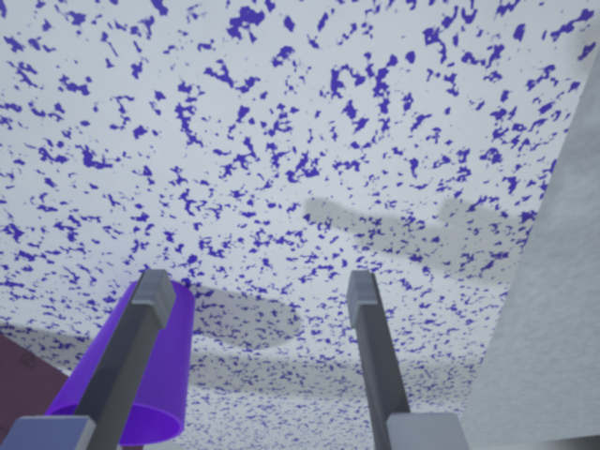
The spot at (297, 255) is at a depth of 0.266 m.
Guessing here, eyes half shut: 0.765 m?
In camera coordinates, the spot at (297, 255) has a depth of 0.266 m.
